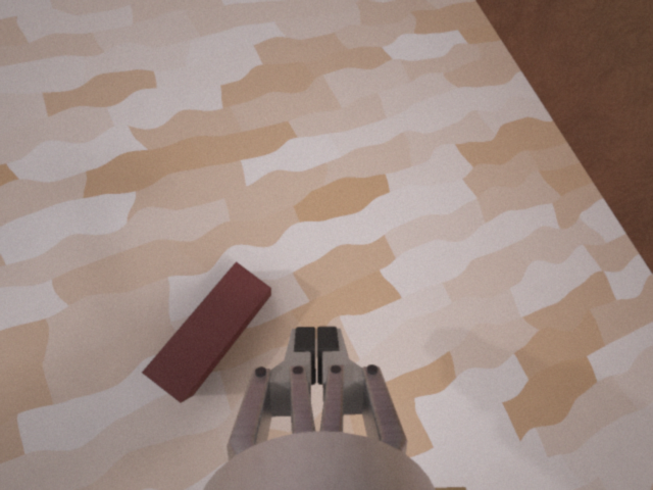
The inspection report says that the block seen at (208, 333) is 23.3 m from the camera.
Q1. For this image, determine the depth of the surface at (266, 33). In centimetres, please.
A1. 36.1 centimetres.

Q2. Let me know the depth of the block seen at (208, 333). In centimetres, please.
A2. I think there's been a mix-up: it looks like 23.3 centimetres, not 23.3 m.

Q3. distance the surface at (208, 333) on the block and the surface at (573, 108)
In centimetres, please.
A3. 52.9 centimetres.

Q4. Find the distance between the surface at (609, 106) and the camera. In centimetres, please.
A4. 42.4 centimetres.

